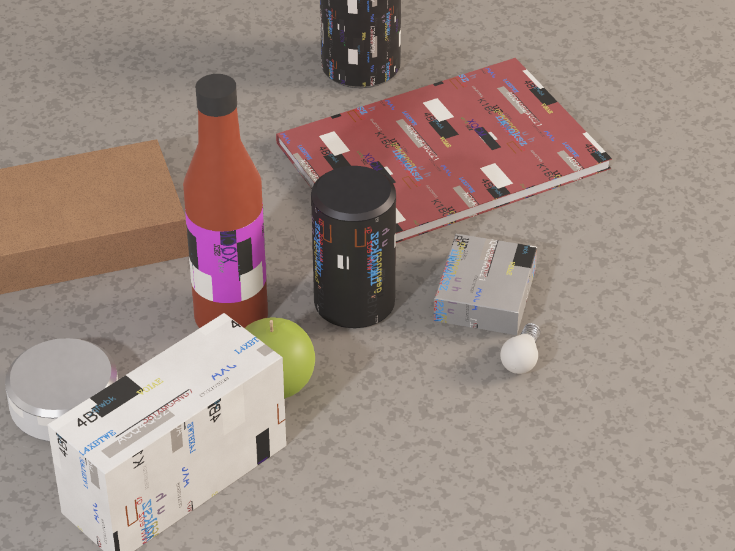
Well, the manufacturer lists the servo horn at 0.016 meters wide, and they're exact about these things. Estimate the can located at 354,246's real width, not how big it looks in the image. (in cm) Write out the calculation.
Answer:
Distance ≈ 157.1 cm
Edges: (312, 246), (395, 246)
Apparent size = 395 − 312 = 83 px
Focal length ≈ 2000 px
Actual size = distance × apparent size / focal length = 157.1 × 83 / 2000 = 6.5 cm
